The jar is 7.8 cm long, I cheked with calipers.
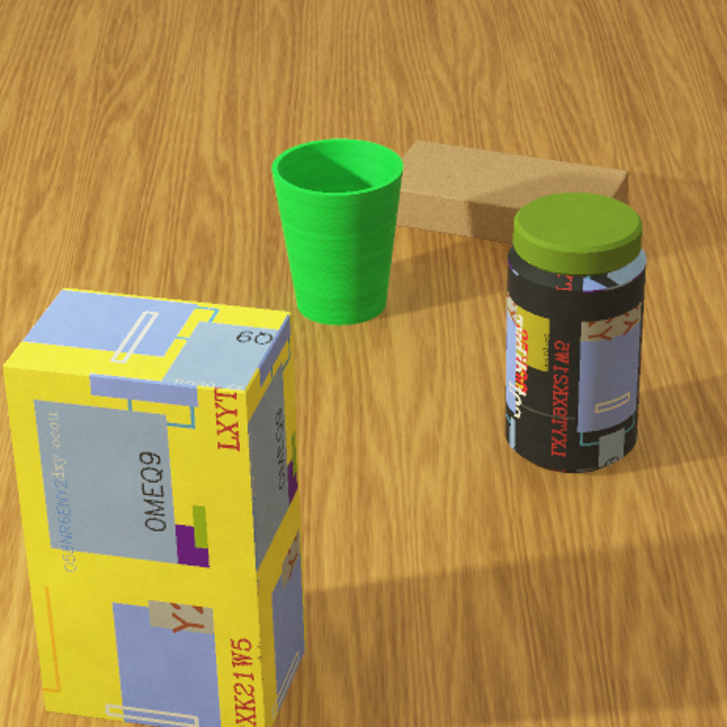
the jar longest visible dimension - 7.8 cm
